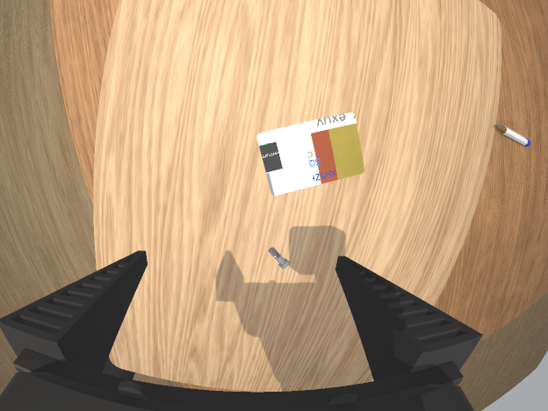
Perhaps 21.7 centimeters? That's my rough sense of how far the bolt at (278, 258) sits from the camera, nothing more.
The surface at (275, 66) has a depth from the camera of 19.7 centimeters.
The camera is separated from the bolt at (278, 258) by 23.9 centimeters.
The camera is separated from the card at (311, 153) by 22.1 centimeters.
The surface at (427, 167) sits 23.9 centimeters from the camera.
